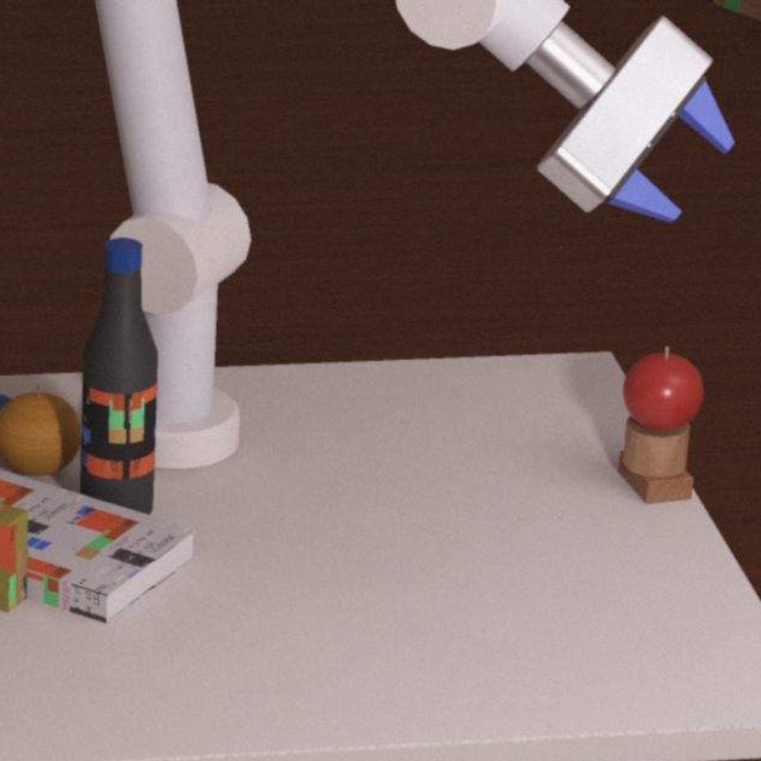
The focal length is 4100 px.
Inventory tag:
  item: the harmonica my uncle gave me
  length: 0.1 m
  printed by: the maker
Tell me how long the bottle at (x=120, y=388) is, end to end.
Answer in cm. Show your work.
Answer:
Distance from the camera ≈ 325.6 cm
Edges: (116, 505), (124, 238)
Span in pixels = √((124 - 116)² + (505 - 238)²) = 267 px
Actual span = distance from the camera · span in pixels / focal length = 325.6 · 267 / 4100 = 21.2 cm
